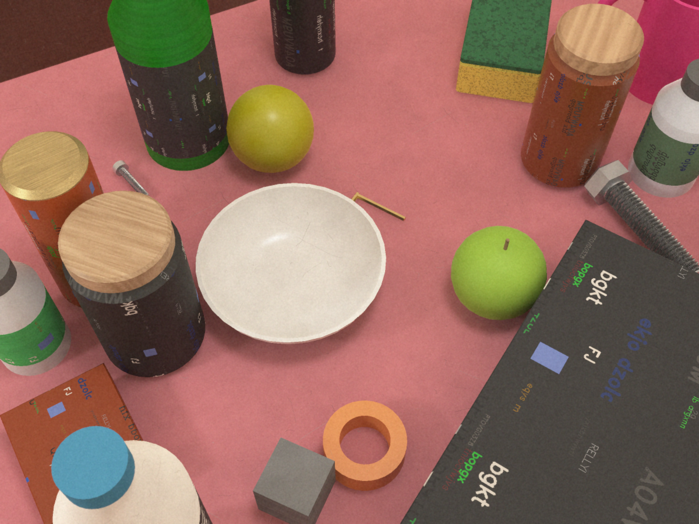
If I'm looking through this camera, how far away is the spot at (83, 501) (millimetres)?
327

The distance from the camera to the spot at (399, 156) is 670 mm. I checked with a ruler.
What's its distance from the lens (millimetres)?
670

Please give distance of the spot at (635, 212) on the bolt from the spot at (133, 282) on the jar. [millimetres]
362

